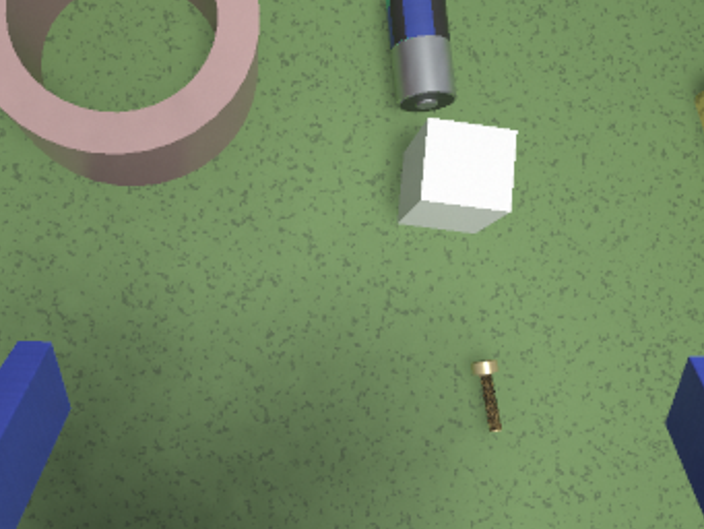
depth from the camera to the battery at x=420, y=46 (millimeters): 319
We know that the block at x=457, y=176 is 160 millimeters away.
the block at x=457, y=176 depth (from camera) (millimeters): 160
